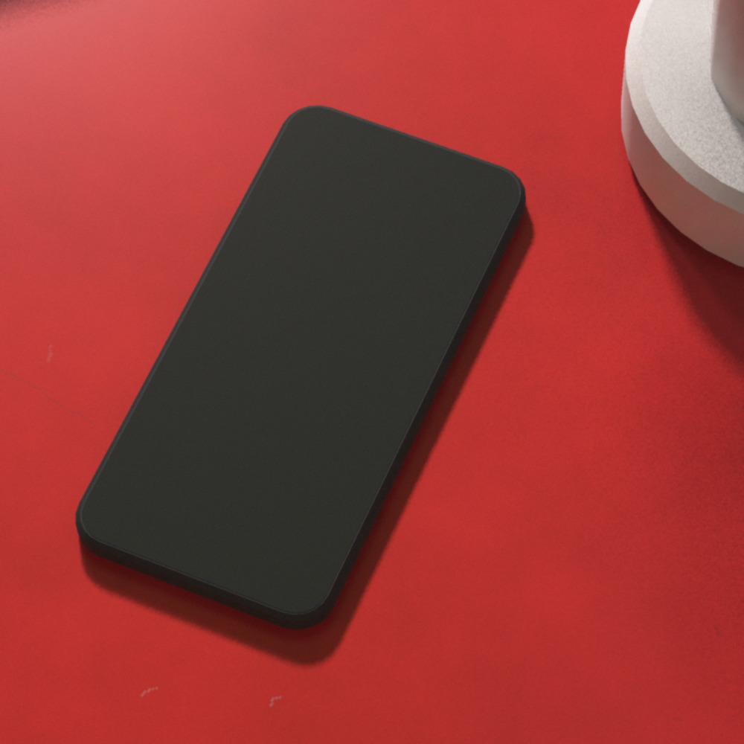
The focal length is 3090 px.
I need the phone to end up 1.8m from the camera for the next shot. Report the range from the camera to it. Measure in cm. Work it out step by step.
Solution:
True size ≈ 7.8 cm
Edge pixels: (185, 305), (423, 420)
Size in the image = √((423 - 185)² + (420 - 305)²) = 264 px
Depth = focal length · true size / size in the image = 3090 · 7.8 / 264 = 91.3 cm
